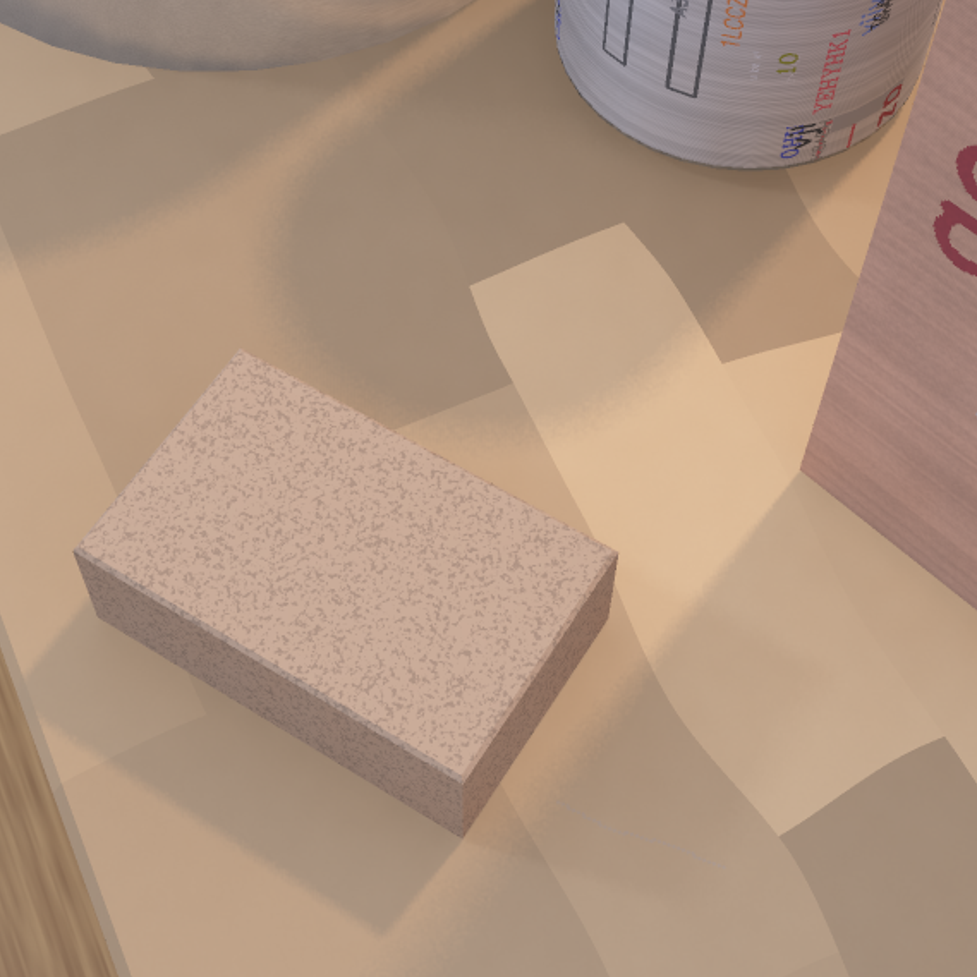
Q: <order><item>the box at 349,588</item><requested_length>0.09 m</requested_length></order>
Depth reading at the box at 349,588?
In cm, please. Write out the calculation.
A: True size ≈ 7.6 cm
Opposite edges: (149, 458), (551, 702)
Apparent size = √((551 − 149)² + (702 − 458)²) = 470 px
Focal length ≈ 1870 px
Depth = focal length × true size / apparent size = 1870 × 7.6 / 470 = 30.2 cm
